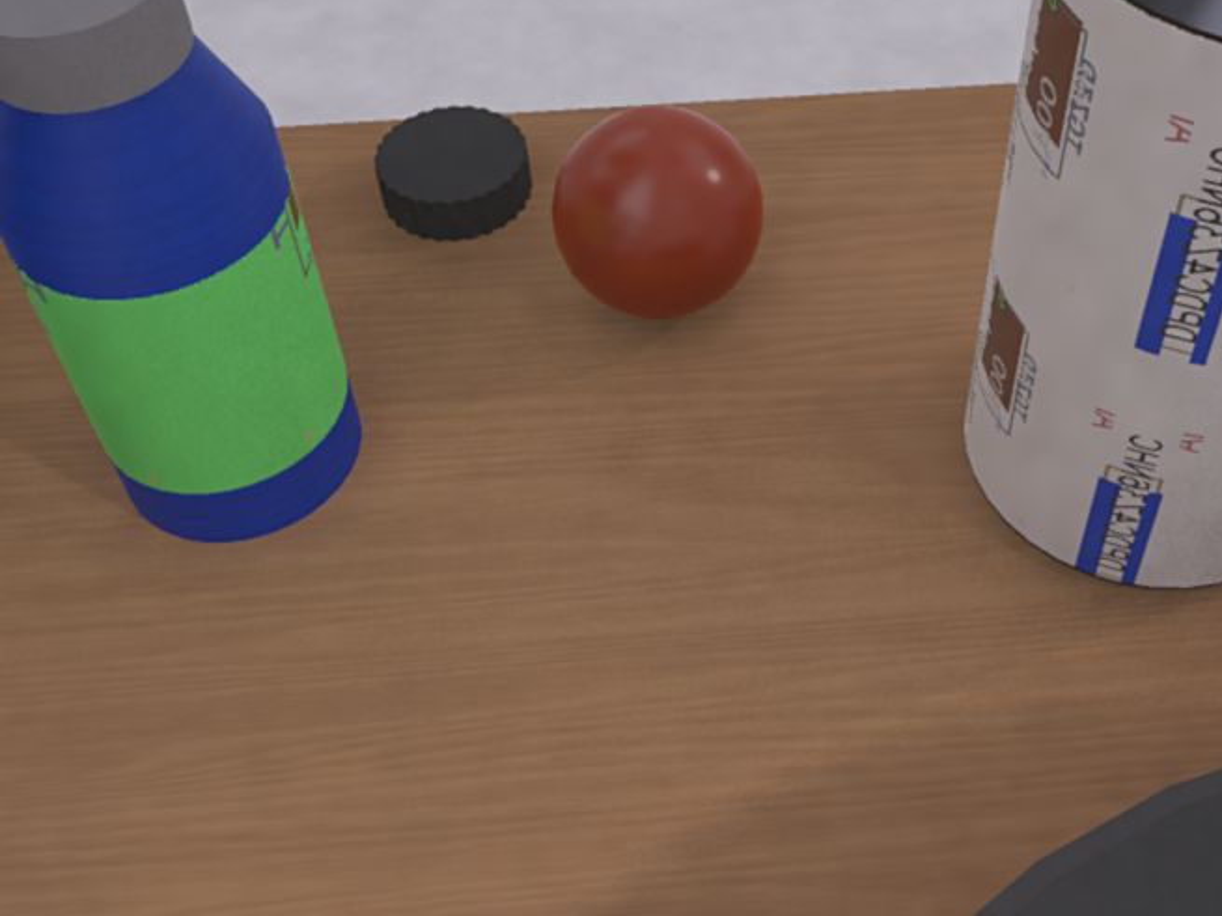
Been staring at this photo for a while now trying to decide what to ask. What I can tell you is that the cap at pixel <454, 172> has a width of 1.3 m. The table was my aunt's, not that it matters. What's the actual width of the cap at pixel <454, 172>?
That 1.3 m doesn't fit this picture. I'd estimate 1.3in.

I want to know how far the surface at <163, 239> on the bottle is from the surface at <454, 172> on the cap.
About 4.3in.

